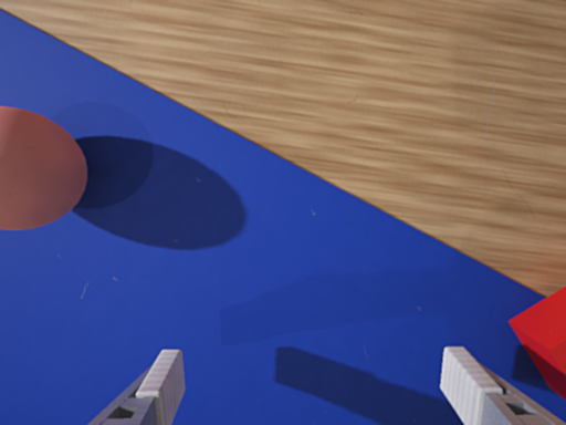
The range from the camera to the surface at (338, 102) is 0.122 m.
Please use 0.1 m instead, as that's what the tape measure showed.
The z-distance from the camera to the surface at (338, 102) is 0.1 m.
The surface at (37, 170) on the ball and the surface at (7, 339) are 0.075 m apart.
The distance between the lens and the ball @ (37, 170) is 0.075 m.
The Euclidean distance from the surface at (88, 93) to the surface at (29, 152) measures 0.032 m.
